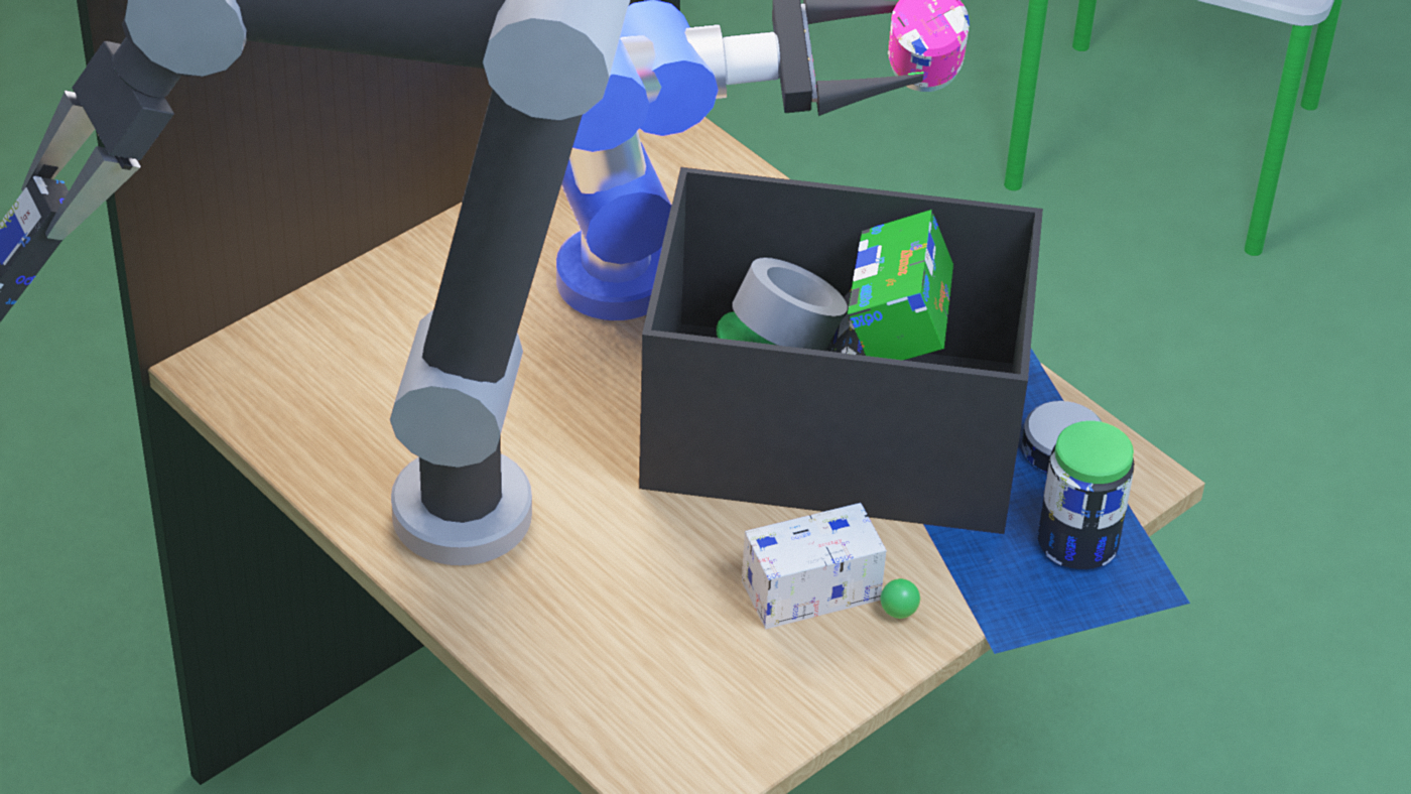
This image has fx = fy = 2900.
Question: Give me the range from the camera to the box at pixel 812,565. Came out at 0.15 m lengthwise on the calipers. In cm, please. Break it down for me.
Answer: Physical size ~ 15.0 cm (as stated)
Edge pixels: (743, 583), (884, 548)
Size in the image = sqrt((884 - 743)**2 + (583 - 548)**2) = 145 px
Distance from the camera = focal length * physical size / size in the image = 2900 * 15.0 / 145 = 300.0 cm
